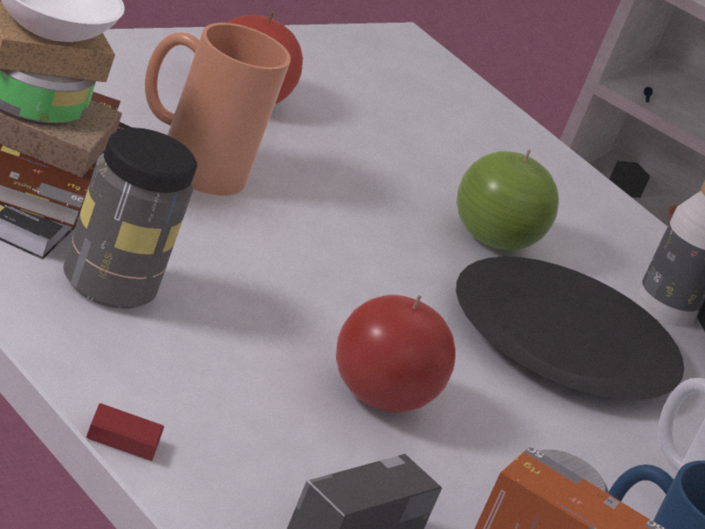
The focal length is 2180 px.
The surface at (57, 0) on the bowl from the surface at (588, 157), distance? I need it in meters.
Roughly 1.39 m.

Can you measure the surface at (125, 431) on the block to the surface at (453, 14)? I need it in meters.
Approximately 3.24 m.

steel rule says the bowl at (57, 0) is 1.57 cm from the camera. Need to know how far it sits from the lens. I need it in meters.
It looks closer to 1.57 m, so I'd double-check that 1.57 cm.

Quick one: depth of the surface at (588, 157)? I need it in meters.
2.85 m, roughly.

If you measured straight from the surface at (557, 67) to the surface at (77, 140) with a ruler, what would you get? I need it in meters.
The distance is about 2.98 m.

